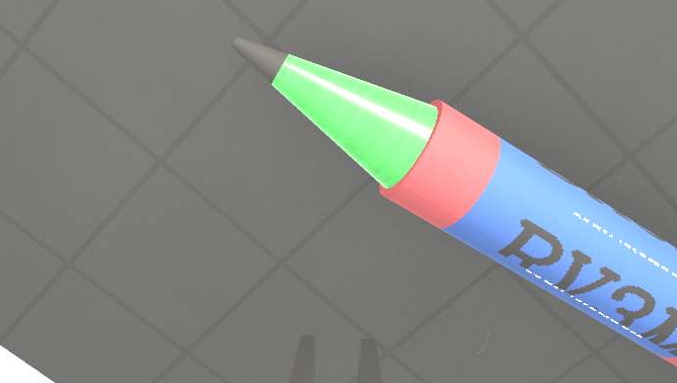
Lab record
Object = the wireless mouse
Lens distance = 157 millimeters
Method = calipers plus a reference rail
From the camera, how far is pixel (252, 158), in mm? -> 99
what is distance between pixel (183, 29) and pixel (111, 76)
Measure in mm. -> 15
